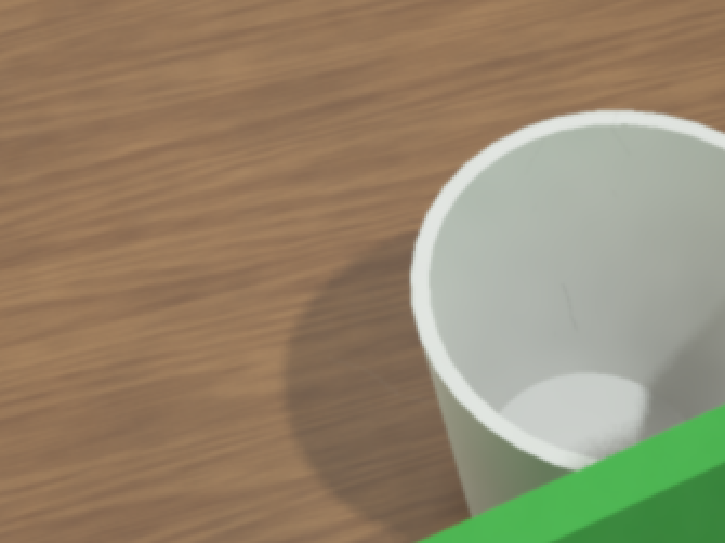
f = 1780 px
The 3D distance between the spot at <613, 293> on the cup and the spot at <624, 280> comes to 0.005 meters.
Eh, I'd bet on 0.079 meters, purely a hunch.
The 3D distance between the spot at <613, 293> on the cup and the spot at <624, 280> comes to 0.005 meters.
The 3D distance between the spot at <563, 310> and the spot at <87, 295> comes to 0.11 meters.
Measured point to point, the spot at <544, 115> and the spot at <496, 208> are 0.099 meters apart.
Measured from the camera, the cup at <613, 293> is 0.365 meters away.
